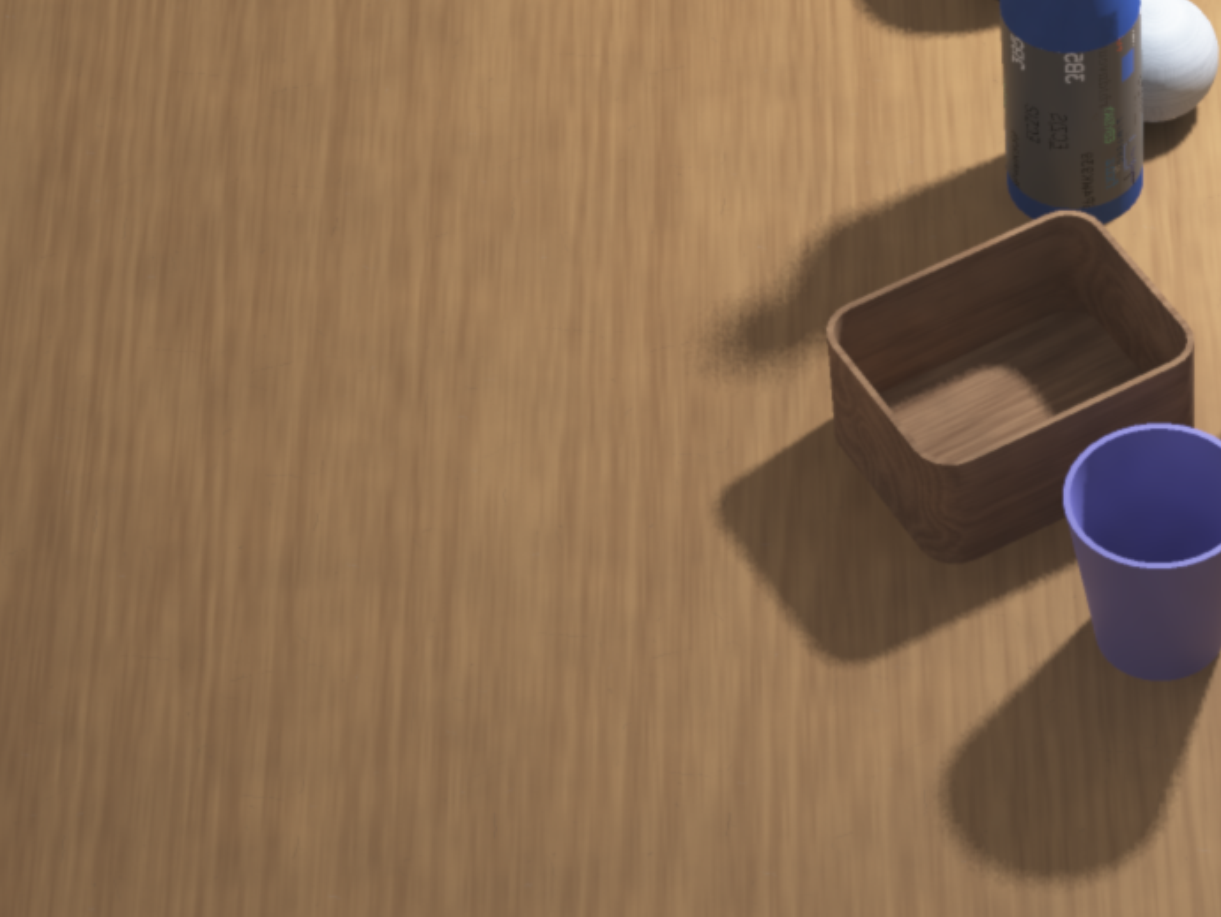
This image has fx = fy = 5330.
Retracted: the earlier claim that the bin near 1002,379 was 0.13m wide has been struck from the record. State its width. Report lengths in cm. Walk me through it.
Depth ≈ 255.3 cm
Endpoints: (852, 460), (1172, 308)
Size in pixels = sqrt((1172 - 852)^2 + (460 - 308)^2) = 354 px
Real size = depth * size in pixels / focal length = 255.3 * 354 / 5330 = 17.0 cm
